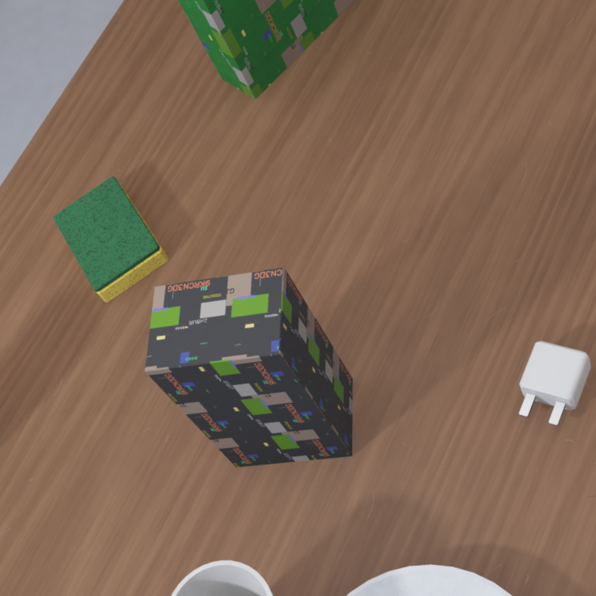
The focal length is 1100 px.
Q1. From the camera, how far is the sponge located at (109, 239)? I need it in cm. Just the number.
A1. 97.4

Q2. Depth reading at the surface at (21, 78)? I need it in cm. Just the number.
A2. 232.5

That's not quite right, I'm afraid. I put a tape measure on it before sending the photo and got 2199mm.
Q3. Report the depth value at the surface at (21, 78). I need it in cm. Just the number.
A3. 219.9

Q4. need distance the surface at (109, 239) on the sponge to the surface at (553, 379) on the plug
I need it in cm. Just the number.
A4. 39.3

